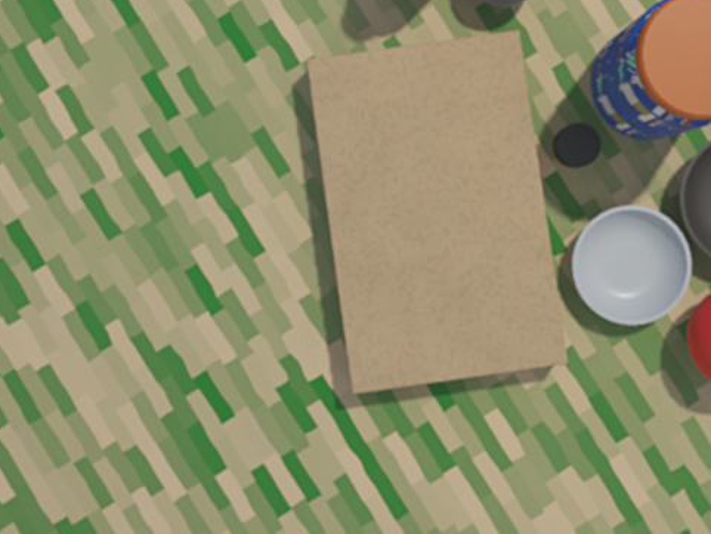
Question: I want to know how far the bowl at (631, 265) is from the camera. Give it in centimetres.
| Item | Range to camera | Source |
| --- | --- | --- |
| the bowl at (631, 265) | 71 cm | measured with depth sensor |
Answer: 71 cm

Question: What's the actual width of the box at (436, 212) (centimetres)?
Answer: 15 cm

